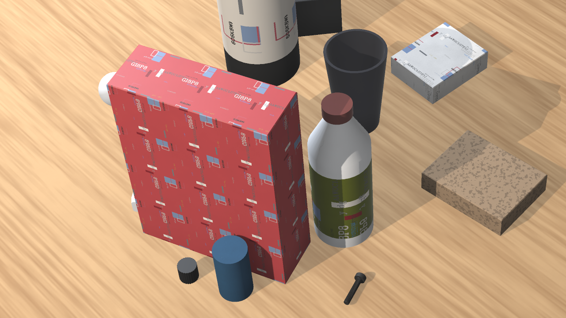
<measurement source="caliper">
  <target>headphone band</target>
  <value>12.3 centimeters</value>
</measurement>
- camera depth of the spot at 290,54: 143.4 centimeters
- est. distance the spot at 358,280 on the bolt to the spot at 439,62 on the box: 30.6 centimeters
